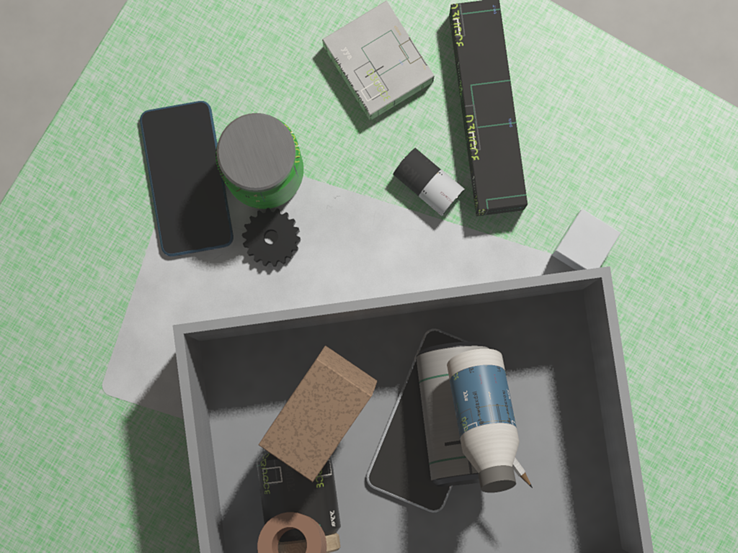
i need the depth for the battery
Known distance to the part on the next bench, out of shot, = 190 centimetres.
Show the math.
True size ≈ 6.2 cm
Edge pixels: (403, 160), (453, 202)
Size in the image = sqrt((453 - 403)^2 + (202 - 160)^2) = 65 px
Focal length ≈ 1470 px
Depth = focal length * true size / size in the image = 1470 * 6.2 / 65 = 140.2 cm
